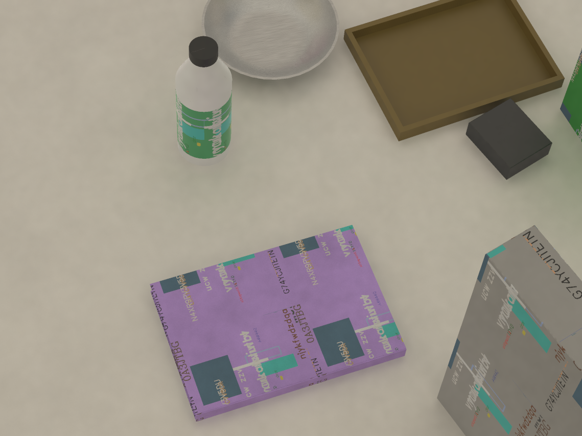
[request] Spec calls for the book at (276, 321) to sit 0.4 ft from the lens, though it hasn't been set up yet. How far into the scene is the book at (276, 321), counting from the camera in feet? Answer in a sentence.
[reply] It's 5 ft away.
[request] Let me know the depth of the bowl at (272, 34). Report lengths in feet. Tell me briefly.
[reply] Looks like 5.6 ft.
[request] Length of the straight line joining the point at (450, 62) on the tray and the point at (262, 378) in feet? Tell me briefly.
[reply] Somewhere around 1.5 ft.
